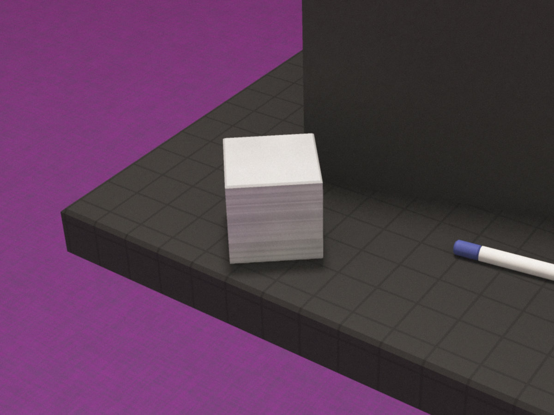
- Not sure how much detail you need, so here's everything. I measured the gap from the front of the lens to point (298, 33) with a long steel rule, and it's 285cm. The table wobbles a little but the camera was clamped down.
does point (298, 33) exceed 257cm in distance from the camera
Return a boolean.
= true
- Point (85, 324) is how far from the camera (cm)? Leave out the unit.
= 188
